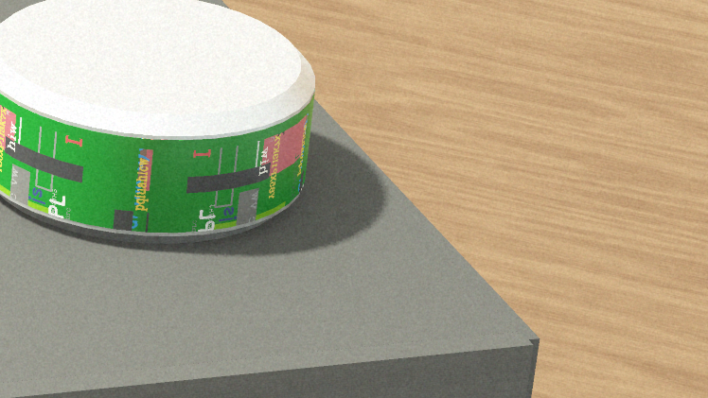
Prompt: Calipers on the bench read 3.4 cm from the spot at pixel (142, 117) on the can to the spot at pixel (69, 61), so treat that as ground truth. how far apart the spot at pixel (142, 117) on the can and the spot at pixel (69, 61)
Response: 3.4 cm

